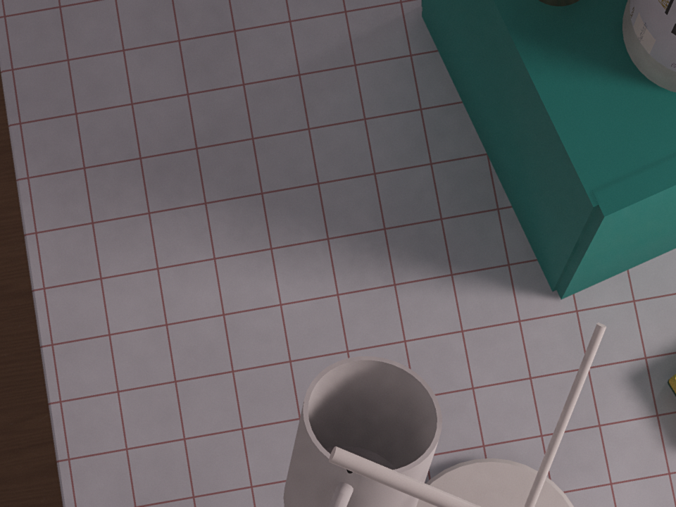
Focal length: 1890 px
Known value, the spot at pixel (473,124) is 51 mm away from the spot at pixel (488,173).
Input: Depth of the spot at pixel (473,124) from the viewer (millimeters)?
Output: about 1868 mm
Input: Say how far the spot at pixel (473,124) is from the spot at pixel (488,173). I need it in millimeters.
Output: 51 mm
